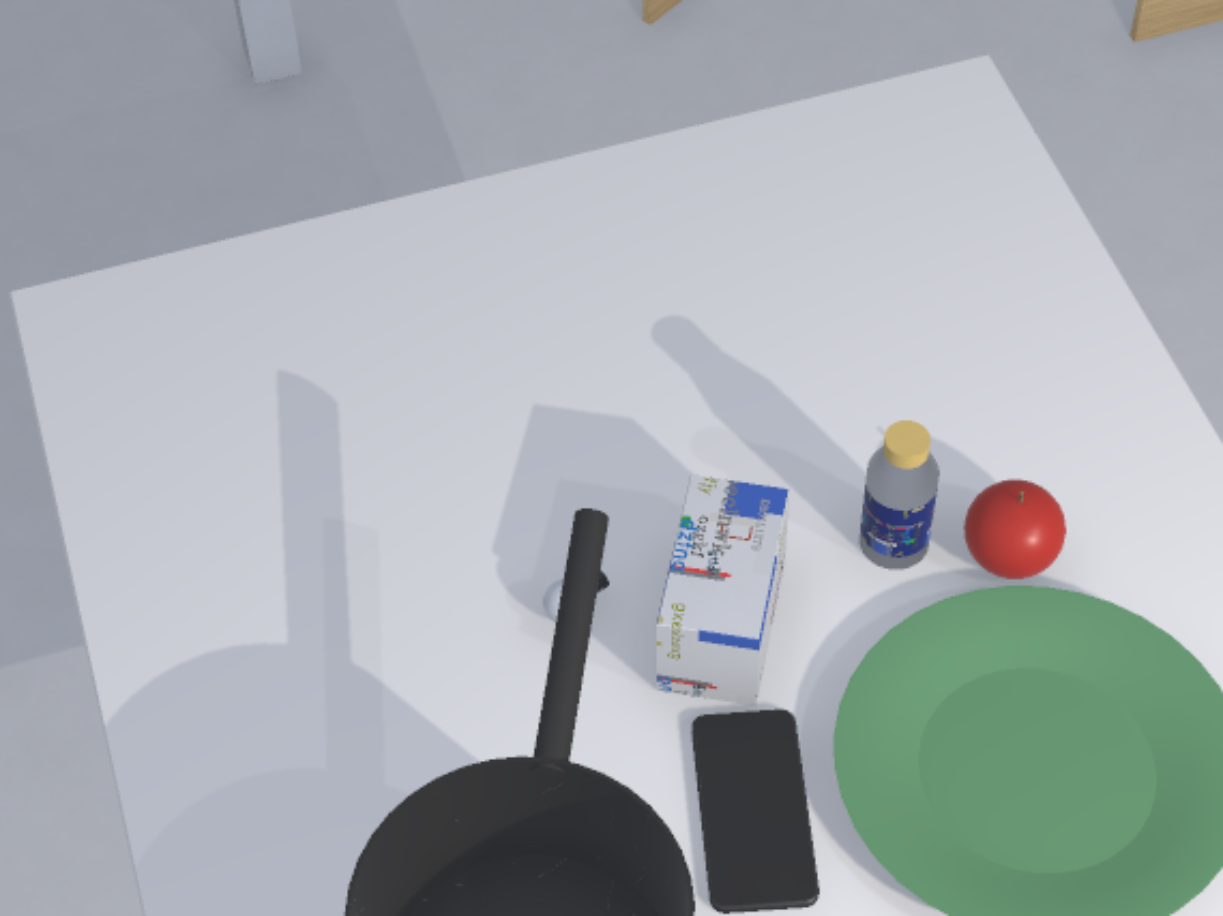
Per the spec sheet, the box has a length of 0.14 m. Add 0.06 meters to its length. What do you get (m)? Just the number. 0.2
